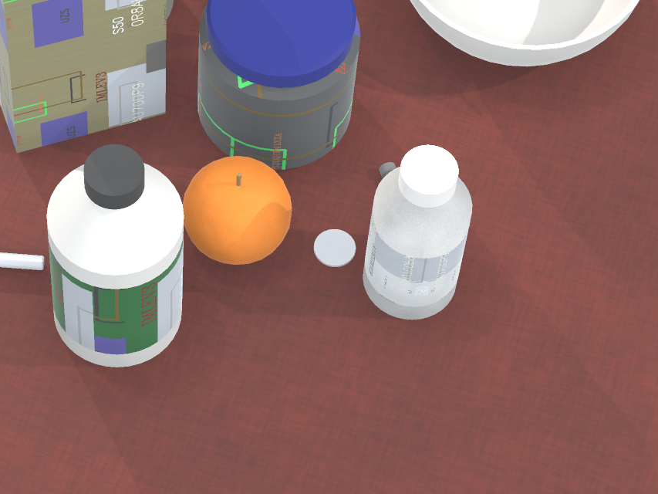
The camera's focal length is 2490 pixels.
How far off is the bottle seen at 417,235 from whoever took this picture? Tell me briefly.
1.29 m.
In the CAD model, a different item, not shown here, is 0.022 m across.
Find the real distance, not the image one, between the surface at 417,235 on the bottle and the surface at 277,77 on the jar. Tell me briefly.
About 0.12 m, straight-line.
